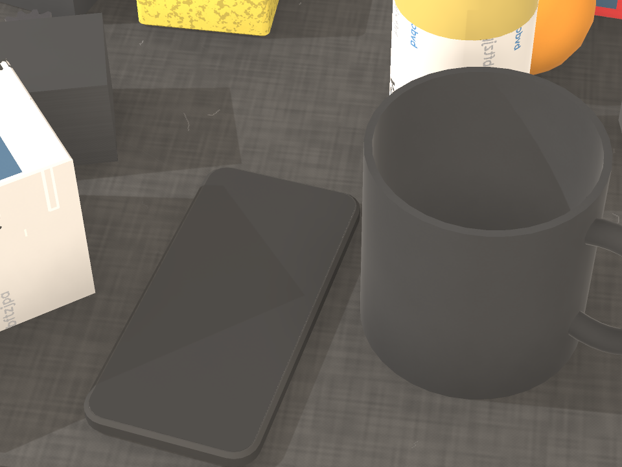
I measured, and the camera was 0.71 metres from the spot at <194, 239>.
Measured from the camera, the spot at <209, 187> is 0.734 metres away.
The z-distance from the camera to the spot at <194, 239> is 0.71 metres.
